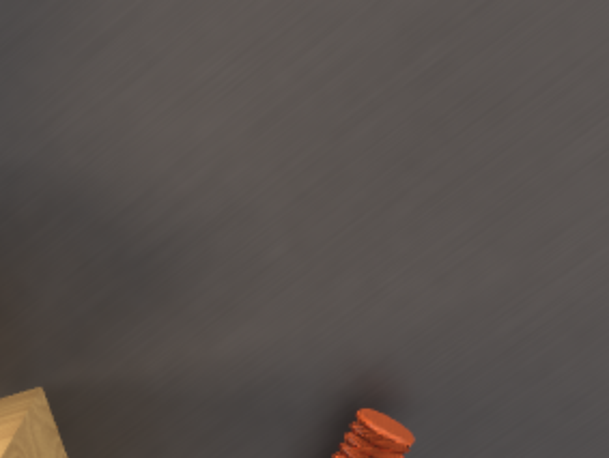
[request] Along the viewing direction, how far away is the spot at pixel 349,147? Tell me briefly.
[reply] The range from the camera to the spot at pixel 349,147 is 0.17m.
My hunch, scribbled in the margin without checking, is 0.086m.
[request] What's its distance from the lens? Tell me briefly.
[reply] The camera sees the spot at pixel 349,147 at a depth of 0.17m.
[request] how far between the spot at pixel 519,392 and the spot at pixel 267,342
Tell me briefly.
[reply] The 3D distance between the spot at pixel 519,392 and the spot at pixel 267,342 comes to 0.041m.
